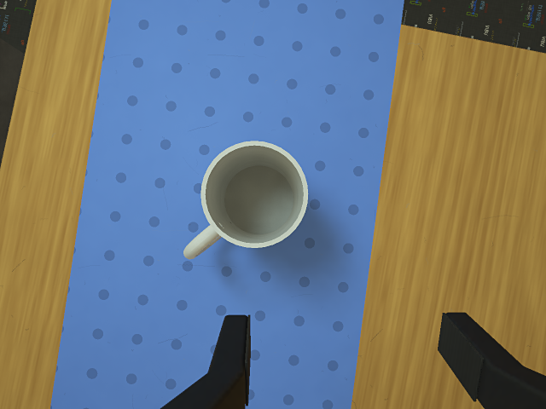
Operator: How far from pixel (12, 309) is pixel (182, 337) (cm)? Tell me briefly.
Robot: Straight-line distance, pixel (182, 337) to pixel (12, 309): 16.1 centimeters.
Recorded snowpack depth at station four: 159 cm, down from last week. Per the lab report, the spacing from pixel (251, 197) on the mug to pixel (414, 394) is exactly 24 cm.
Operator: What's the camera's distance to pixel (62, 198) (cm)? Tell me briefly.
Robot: The depth at pixel (62, 198) is 35.5 centimeters.
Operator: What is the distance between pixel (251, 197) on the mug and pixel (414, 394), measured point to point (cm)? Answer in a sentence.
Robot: The straight-line distance between pixel (251, 197) on the mug and pixel (414, 394) is 24 centimeters.
